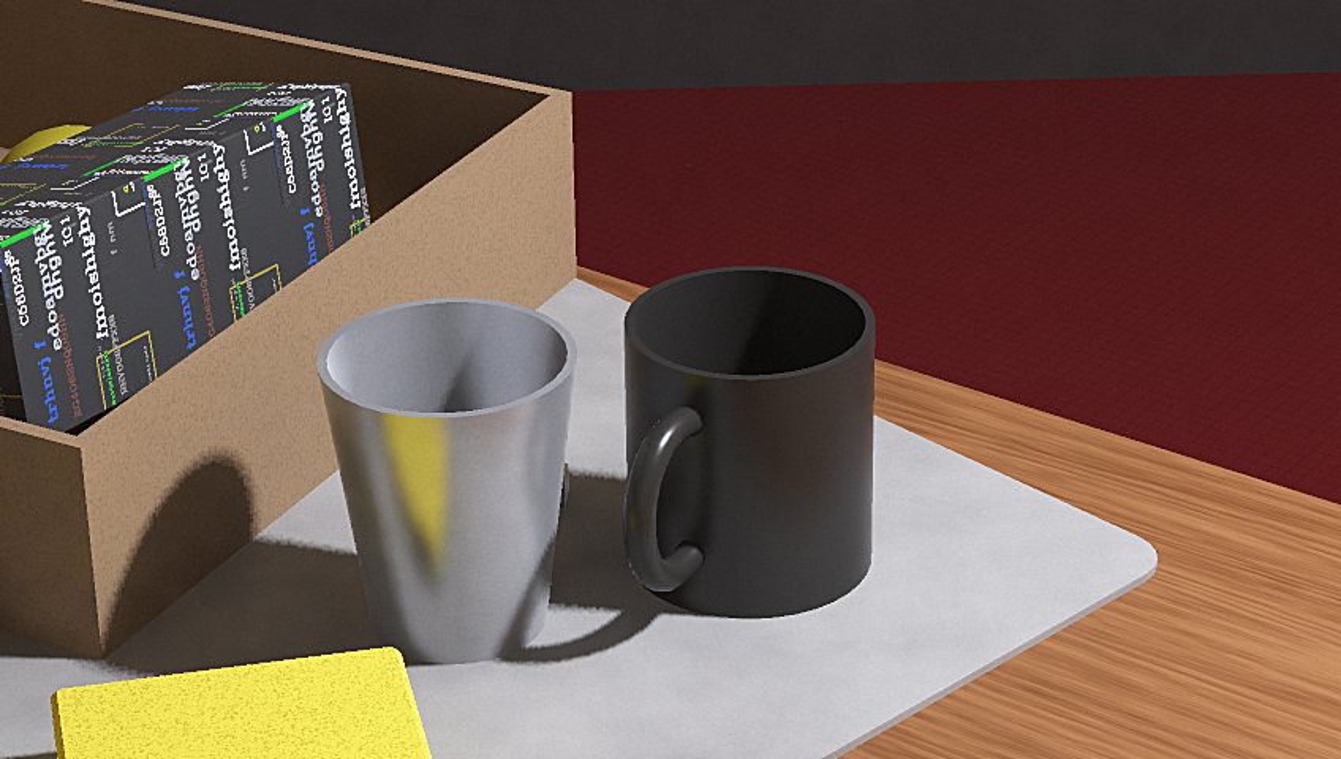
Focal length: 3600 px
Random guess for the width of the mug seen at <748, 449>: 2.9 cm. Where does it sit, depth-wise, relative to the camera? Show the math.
Physical size ≈ 7.7 cm
Edge pixels: (627, 441), (872, 441)
Size in the image = 872 - 627 = 245 px
Depth = focal length × physical size / size in the image = 3600 × 7.7 / 245 = 113.1 cm
